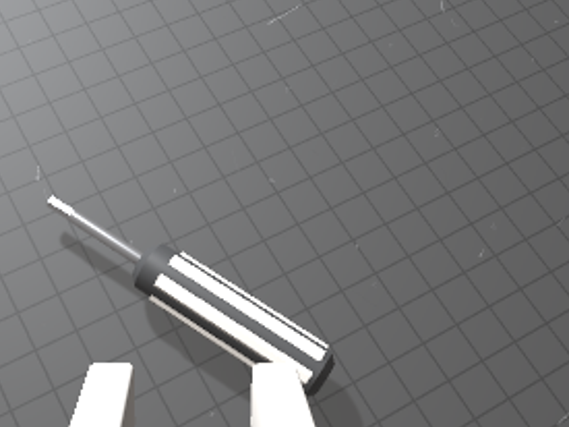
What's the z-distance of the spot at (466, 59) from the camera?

32.8 centimetres.

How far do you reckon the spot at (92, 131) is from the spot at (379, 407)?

15.2 centimetres.

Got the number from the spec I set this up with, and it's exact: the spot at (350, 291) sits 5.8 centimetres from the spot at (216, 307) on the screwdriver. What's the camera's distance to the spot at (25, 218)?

25.6 centimetres.

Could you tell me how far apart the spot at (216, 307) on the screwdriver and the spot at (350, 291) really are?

5.8 centimetres.

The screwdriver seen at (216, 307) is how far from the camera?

23.3 centimetres.

